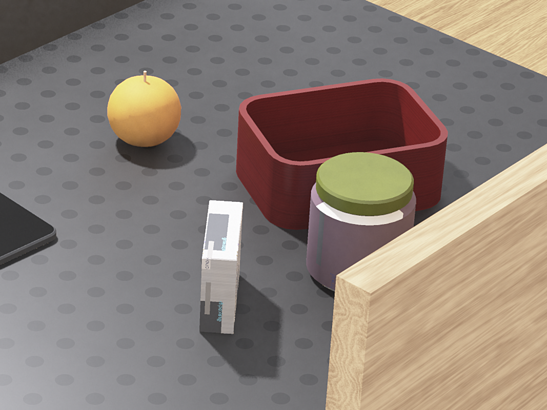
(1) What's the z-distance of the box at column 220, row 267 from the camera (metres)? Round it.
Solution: approx. 1.6 m
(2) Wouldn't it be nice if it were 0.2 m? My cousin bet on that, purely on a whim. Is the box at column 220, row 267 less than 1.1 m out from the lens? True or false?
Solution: false
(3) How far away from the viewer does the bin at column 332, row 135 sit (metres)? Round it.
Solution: approx. 1.9 m
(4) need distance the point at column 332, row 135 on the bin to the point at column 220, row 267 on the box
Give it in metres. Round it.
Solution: approx. 0.3 m
